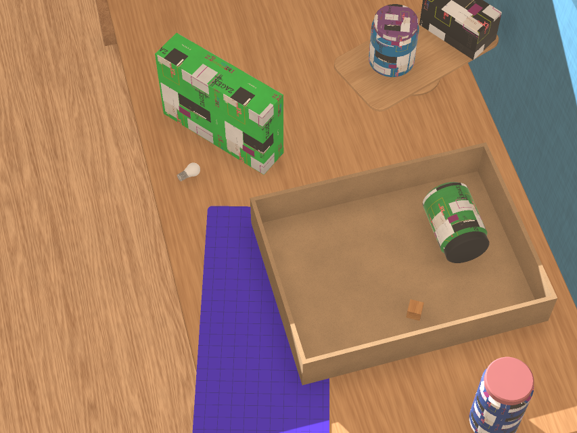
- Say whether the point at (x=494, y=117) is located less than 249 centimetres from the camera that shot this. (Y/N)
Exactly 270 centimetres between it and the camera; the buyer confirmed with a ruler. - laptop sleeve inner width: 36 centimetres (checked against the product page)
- N.
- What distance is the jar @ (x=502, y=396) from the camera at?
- It's 195 centimetres away.
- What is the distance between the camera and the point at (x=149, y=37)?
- Depth: 261 centimetres.
